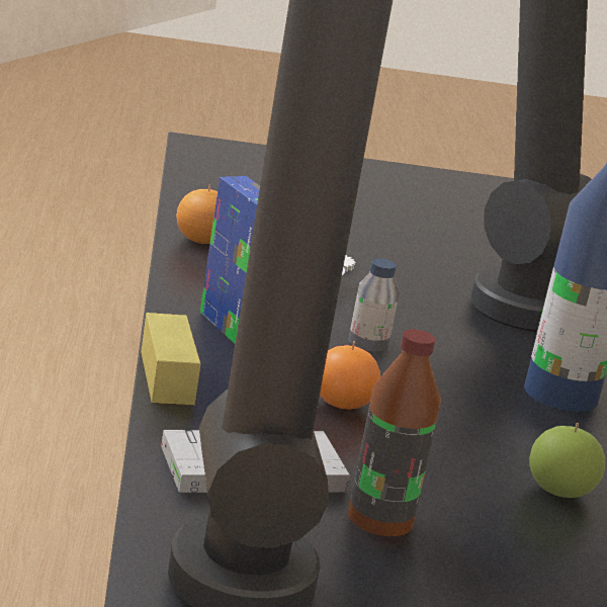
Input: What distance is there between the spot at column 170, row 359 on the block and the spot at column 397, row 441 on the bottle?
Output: 0.31 m
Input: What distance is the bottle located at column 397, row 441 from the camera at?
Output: 1.35 m
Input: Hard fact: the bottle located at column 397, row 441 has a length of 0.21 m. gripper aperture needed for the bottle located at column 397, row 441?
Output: 0.07 m
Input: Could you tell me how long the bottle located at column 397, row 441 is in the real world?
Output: 0.21 m
